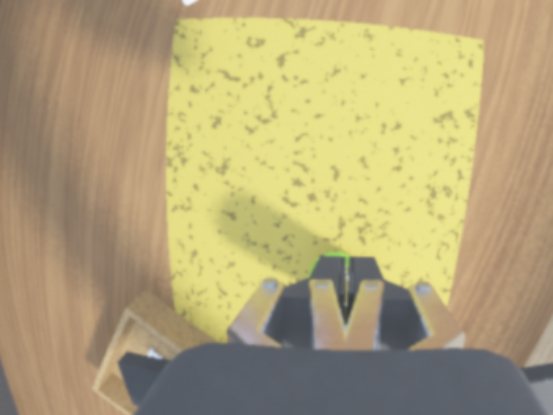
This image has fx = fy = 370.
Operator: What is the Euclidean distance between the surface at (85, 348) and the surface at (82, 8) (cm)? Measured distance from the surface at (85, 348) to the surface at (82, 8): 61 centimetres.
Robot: 61 centimetres
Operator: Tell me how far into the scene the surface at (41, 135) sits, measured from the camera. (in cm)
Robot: 54.1 centimetres
